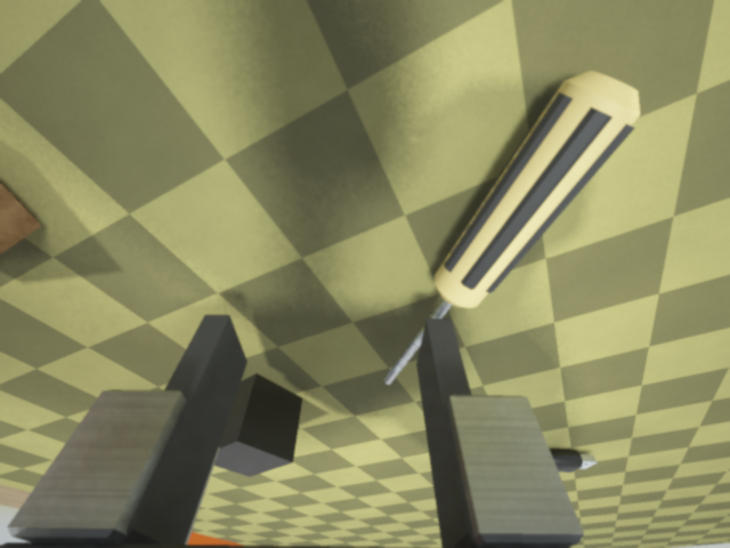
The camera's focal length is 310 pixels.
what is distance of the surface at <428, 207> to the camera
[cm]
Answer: That's 8.7 cm.
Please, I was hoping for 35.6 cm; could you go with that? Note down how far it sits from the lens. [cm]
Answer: Maybe 8.7 cm.
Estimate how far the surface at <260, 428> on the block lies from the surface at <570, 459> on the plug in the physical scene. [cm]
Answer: My estimate is 19 cm.
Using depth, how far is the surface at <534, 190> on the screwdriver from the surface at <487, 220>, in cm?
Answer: Straight line: 1.2 cm.
